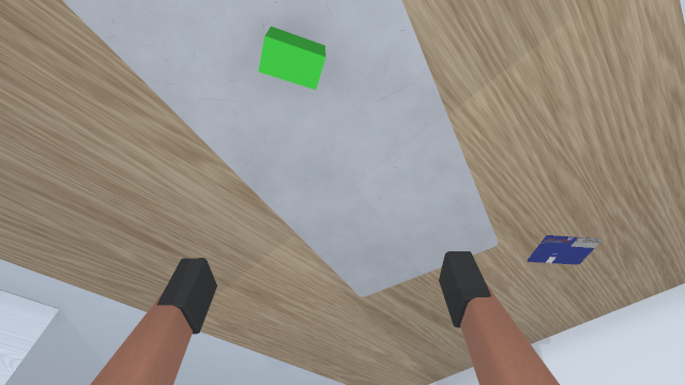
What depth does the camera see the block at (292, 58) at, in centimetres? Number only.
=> 22.2
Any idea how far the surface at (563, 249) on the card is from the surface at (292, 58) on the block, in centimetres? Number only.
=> 44
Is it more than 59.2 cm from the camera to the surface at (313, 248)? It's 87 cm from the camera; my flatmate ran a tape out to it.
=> Yes
